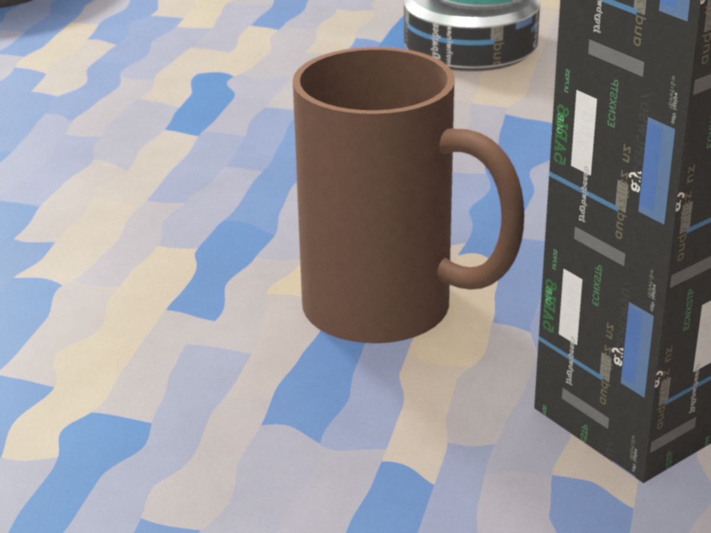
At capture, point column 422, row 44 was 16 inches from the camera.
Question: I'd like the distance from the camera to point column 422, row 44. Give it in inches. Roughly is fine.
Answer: 16

